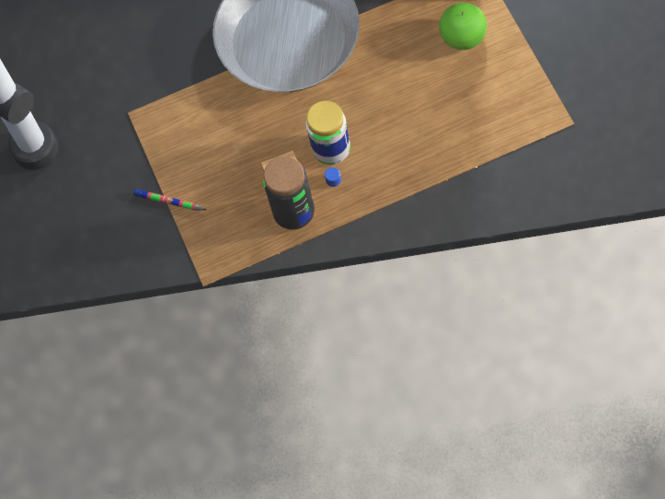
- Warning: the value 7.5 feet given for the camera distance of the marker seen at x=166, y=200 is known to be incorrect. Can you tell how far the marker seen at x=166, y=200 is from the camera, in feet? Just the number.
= 8.3
